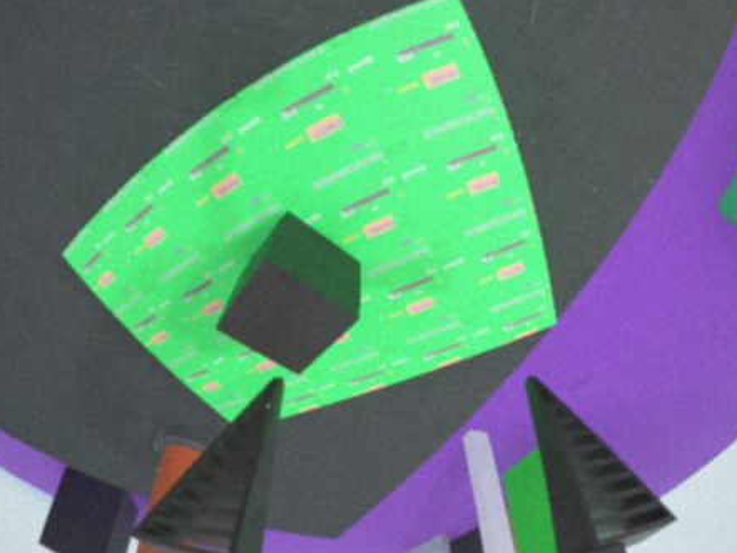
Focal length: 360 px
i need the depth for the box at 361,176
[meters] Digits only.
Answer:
0.159
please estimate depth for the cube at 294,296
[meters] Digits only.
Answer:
0.138
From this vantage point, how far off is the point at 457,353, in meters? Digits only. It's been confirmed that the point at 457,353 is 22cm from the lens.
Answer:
0.22
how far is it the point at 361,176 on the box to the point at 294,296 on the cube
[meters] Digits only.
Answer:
0.062
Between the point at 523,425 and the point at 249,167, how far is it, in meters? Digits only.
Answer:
1.648
